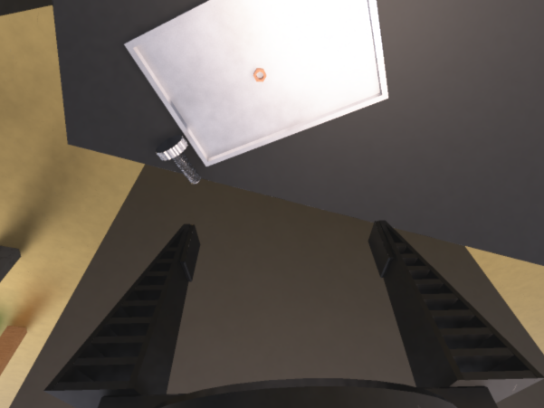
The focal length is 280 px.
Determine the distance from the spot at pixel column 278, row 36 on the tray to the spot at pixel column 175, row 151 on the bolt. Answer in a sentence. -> I get 17.1 centimetres.
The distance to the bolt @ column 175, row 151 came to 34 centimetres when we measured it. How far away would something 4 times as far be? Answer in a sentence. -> It works out to 136 centimetres.
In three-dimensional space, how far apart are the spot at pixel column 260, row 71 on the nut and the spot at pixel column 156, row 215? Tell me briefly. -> 58.6 centimetres
